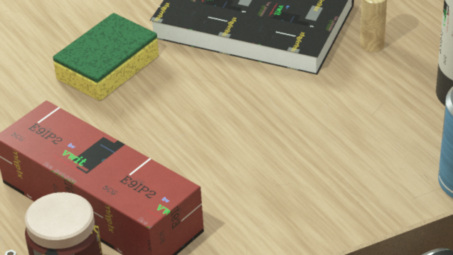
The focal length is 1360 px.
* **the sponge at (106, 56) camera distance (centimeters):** 146
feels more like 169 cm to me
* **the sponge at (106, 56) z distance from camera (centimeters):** 146
